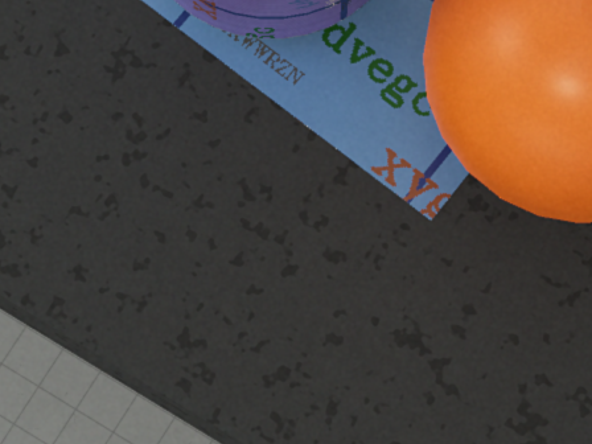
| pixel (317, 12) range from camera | 652 millimetres. |
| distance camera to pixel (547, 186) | 607 millimetres. |
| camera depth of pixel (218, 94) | 668 millimetres. |
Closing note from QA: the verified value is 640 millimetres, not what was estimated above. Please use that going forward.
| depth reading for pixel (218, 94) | 640 millimetres. |
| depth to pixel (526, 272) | 629 millimetres. |
